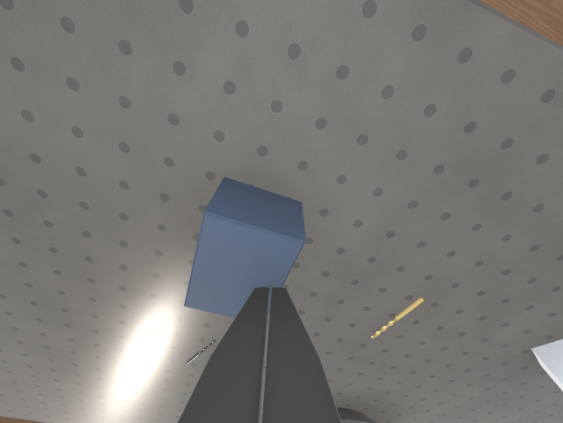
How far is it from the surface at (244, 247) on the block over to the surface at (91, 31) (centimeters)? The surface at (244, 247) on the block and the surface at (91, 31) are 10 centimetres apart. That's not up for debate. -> 10
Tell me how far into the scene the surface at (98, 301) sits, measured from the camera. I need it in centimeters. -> 17.1
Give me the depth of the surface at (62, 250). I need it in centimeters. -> 14.6
